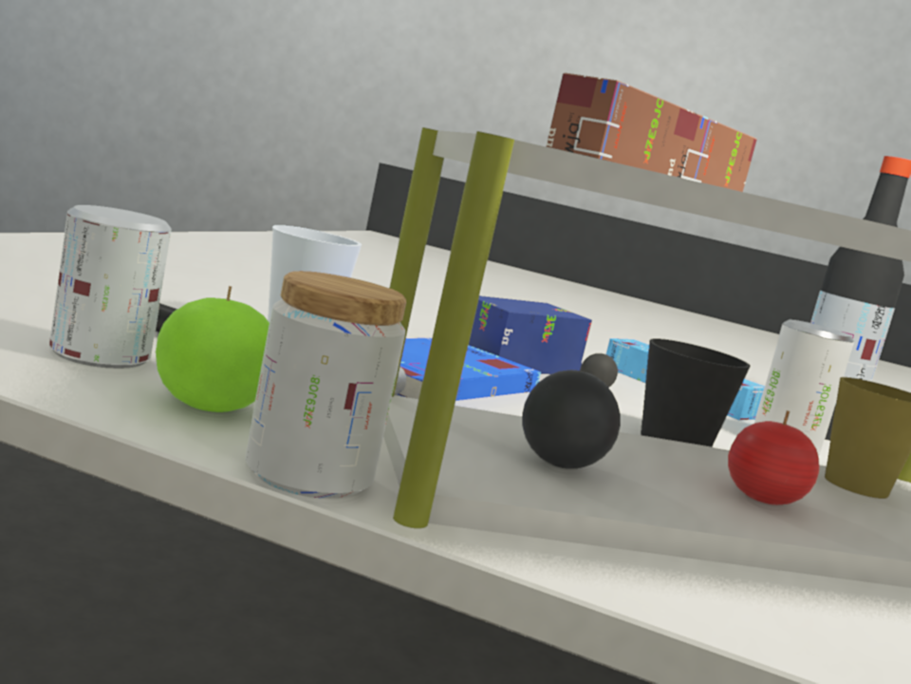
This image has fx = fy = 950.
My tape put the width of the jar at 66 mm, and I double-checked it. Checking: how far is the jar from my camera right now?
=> Approx. 461 mm
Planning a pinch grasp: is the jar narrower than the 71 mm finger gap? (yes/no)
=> Yes
